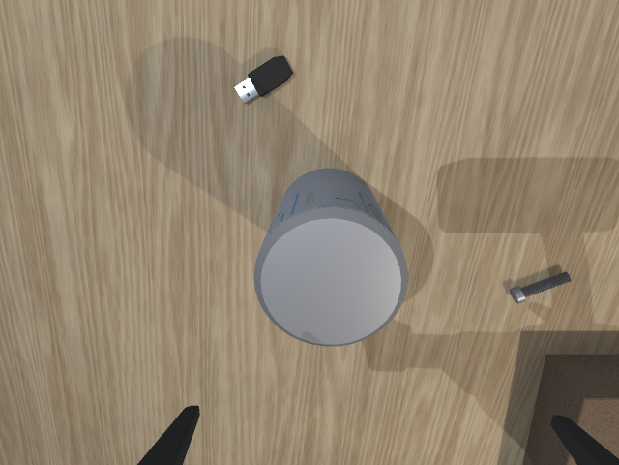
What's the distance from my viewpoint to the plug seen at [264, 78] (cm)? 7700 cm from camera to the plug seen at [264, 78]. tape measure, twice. 7700 cm can't be right. It looks like about 24.4 cm.
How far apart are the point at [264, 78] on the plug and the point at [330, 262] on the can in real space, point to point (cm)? About 13.8 cm
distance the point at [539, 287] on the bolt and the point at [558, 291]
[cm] About 2.4 cm
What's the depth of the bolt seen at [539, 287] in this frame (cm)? About 28.4 cm
